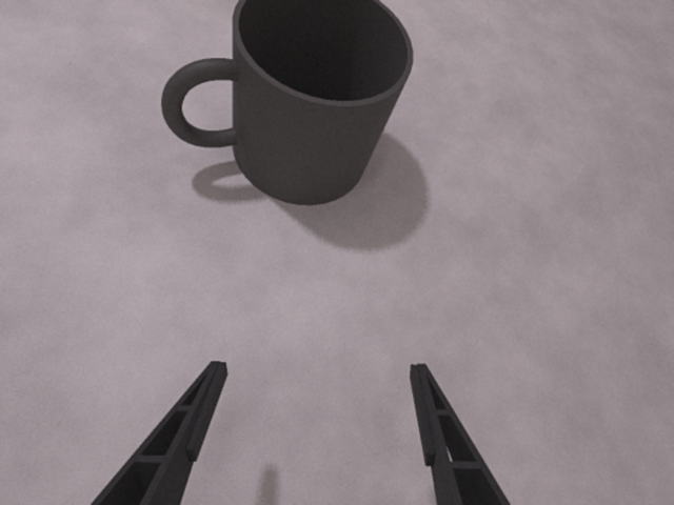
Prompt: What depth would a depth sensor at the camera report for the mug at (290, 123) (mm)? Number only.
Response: 201

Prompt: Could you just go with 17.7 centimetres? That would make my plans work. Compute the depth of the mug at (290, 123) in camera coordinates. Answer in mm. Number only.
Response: 201

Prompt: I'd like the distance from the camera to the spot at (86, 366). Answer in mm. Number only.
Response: 201

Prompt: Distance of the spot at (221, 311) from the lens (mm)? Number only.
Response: 226

